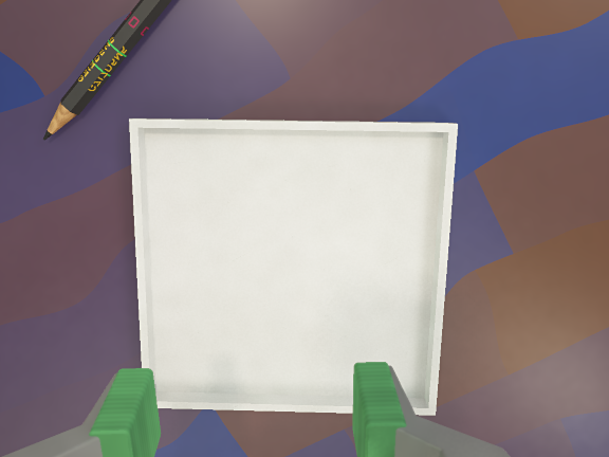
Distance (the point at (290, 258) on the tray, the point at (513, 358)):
4.2in
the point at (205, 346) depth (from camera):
9.8in
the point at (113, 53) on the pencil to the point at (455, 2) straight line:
5.2in
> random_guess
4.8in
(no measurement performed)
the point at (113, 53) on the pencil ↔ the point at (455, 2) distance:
5.2in
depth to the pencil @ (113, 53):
8.5in
